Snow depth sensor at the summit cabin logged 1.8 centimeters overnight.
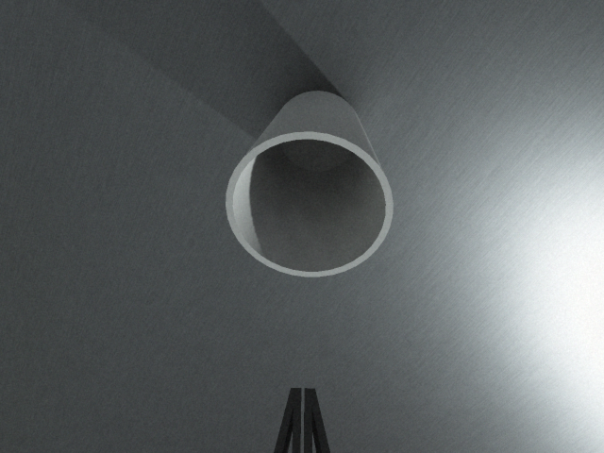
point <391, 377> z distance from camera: 37.5 centimeters
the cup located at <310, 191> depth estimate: 26.7 centimeters
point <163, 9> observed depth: 24.5 centimeters
